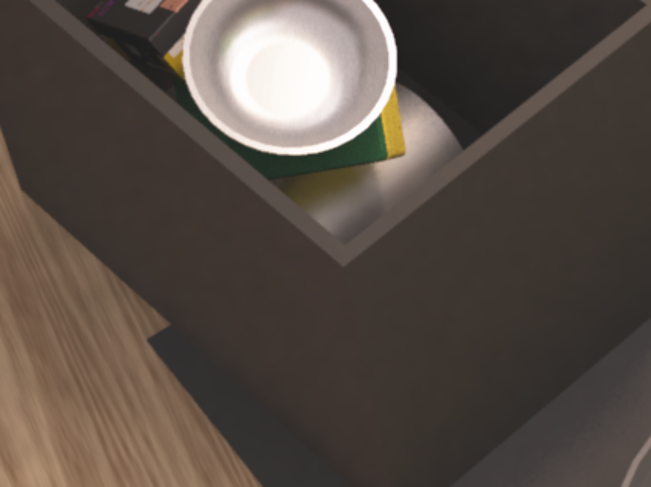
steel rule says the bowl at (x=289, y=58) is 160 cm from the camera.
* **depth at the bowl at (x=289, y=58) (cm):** 160
